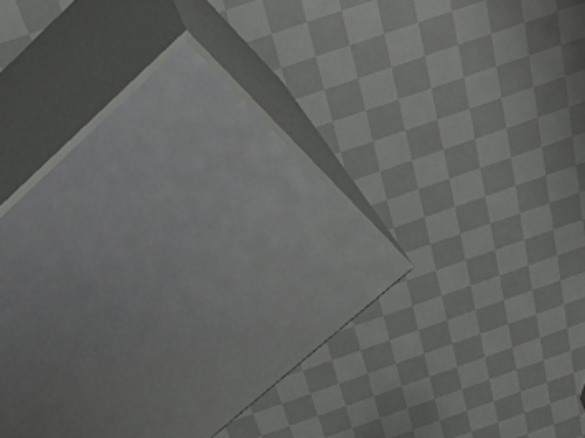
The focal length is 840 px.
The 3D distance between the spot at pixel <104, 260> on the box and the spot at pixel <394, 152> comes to 4.4 inches.
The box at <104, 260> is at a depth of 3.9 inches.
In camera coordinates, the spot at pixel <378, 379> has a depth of 8.9 inches.
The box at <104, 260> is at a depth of 3.9 inches.
